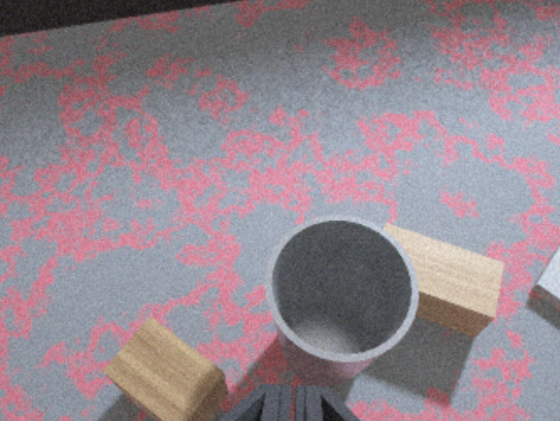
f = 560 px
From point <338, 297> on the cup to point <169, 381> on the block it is 102mm.
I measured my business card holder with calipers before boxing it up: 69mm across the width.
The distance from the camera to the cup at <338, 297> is 316mm.
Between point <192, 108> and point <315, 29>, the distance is 127mm.
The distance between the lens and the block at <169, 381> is 264mm.
